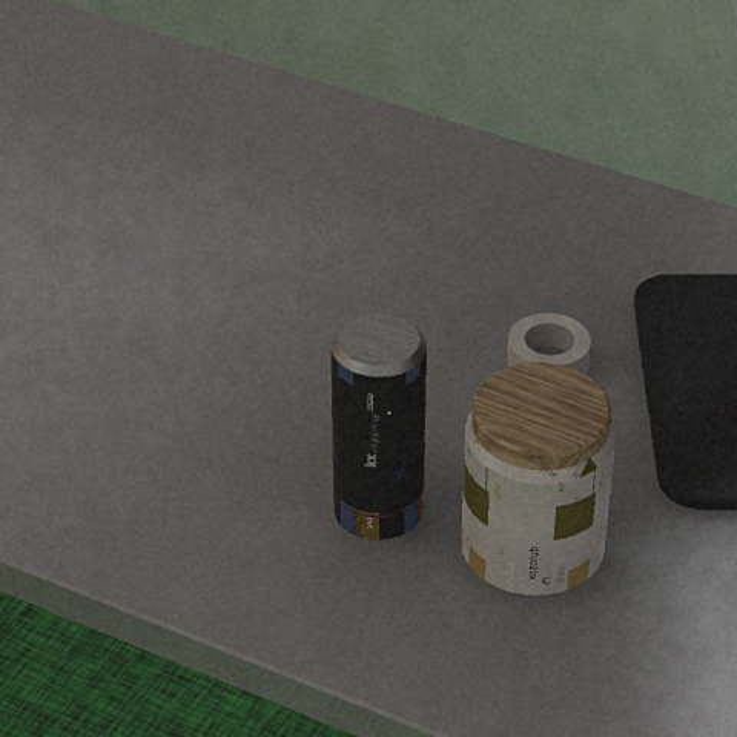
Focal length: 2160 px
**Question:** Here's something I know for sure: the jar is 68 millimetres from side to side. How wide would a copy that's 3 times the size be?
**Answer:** That comes to 204 millimetres.

